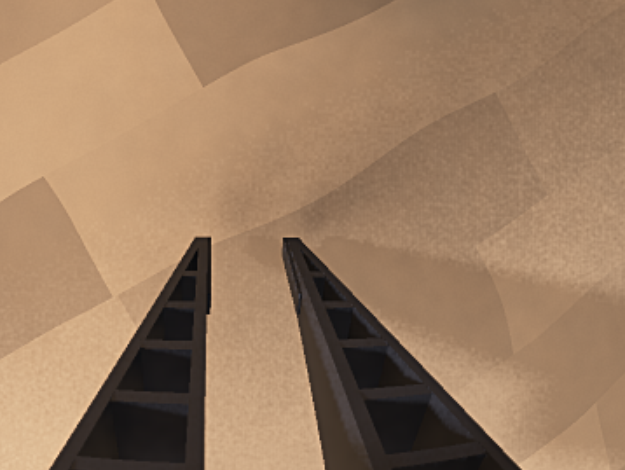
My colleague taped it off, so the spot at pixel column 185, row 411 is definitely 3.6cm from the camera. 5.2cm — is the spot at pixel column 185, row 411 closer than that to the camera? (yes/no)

Yes.

